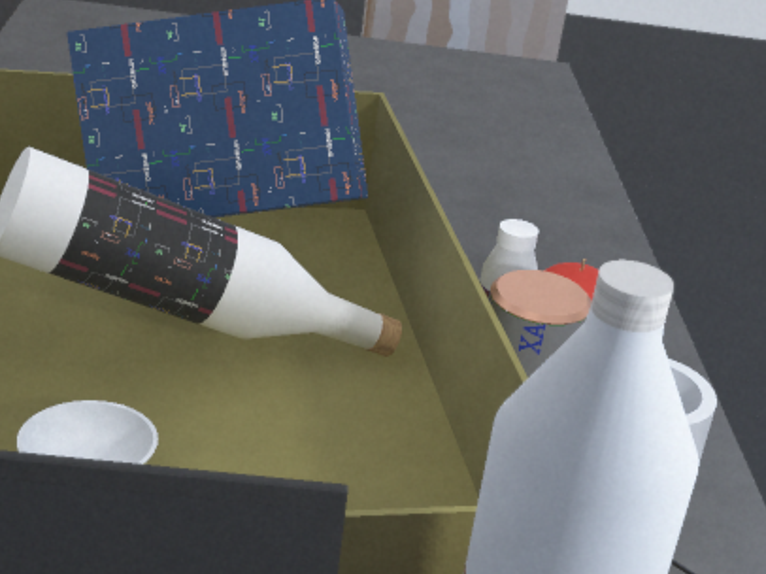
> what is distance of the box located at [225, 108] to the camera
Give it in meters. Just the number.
0.984
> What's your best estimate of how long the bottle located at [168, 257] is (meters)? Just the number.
0.305
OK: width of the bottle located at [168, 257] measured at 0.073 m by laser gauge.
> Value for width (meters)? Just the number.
0.073
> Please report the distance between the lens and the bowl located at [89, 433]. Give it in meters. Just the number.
0.858
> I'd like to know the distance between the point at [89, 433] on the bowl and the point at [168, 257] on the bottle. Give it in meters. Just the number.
0.129
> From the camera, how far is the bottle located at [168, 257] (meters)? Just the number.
0.887
